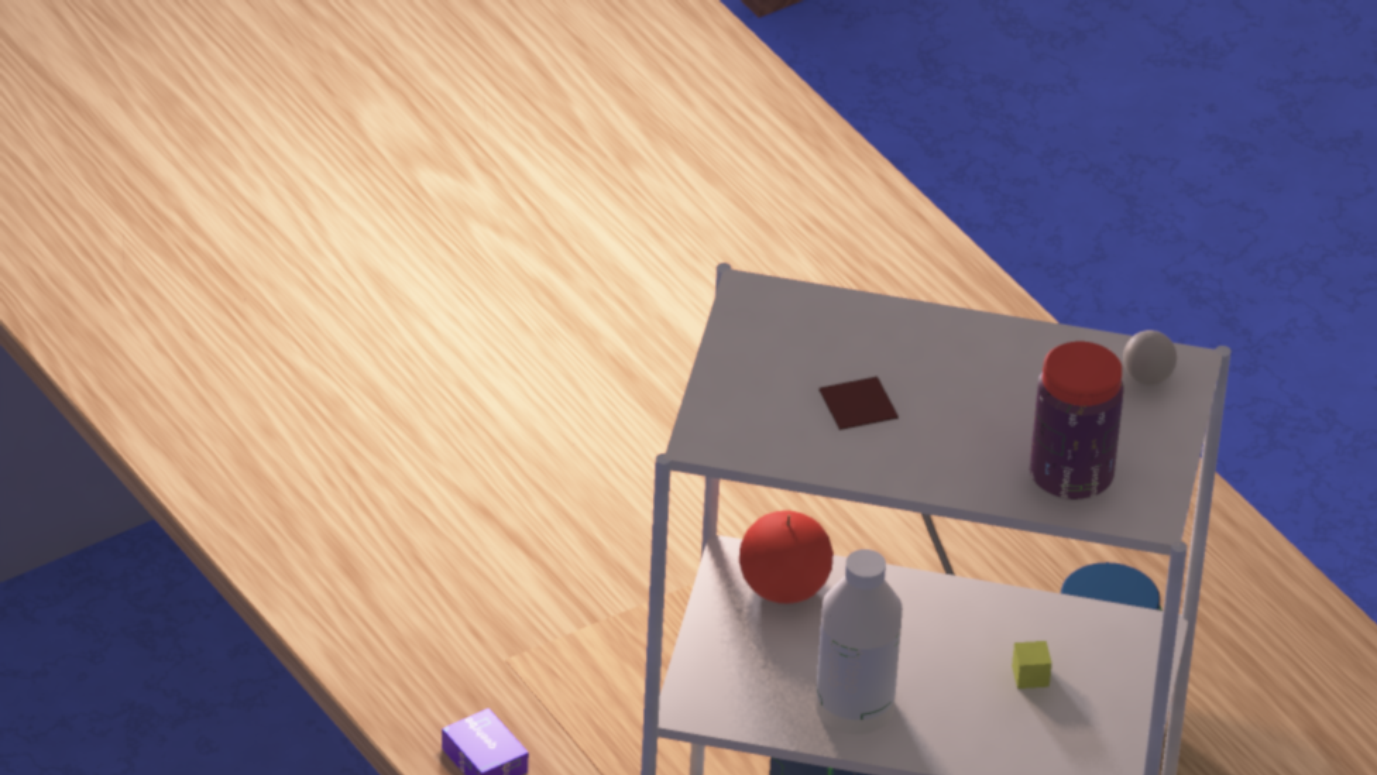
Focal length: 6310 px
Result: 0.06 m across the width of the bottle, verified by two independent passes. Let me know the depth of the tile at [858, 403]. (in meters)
Along the camera's viewing axis, the tile at [858, 403] is 4.62 m out.
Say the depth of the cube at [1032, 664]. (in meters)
The camera is separated from the cube at [1032, 664] by 4.79 m.
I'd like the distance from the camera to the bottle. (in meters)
The camera depth at the bottle is 4.7 m.
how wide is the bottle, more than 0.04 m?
Yes
